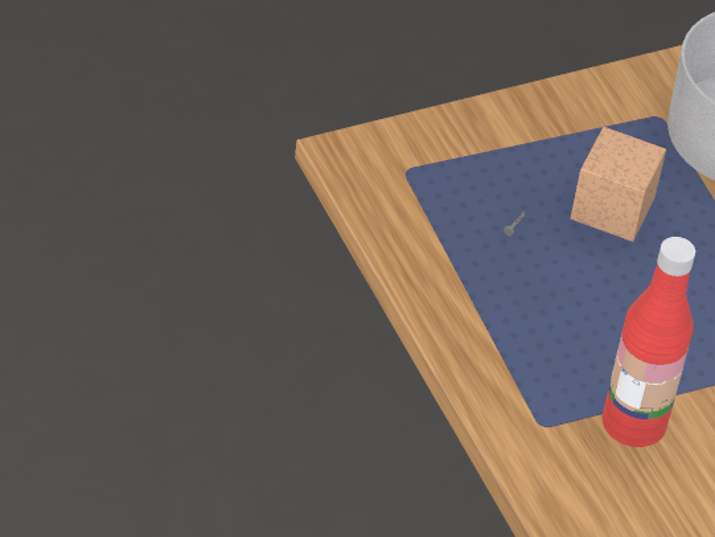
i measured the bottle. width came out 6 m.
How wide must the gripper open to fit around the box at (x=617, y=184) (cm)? about 8 cm
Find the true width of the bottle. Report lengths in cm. I think there's been a mix-up: it looks like 6 cm, not 6 m.
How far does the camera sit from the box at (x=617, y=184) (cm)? about 260 cm
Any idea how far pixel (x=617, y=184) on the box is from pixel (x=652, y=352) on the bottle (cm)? about 27 cm
